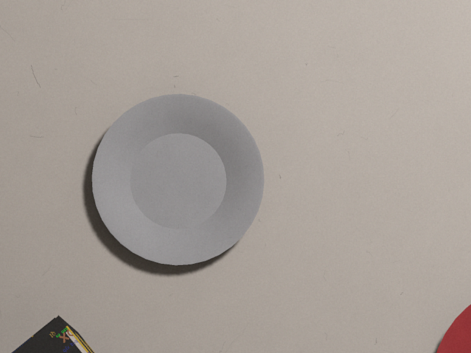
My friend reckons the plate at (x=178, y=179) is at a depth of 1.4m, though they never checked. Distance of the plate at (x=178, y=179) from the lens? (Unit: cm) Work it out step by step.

Physical size ≈ 16.0 cm
Edge pixels: (101, 141), (254, 217)
Size in the image = √((254 - 101)² + (217 - 141)²) = 171 px
Focal length ≈ 2190 px
Distance = focal length · physical size / size in the image = 2190 · 16.0 / 171 = 204.9 cm
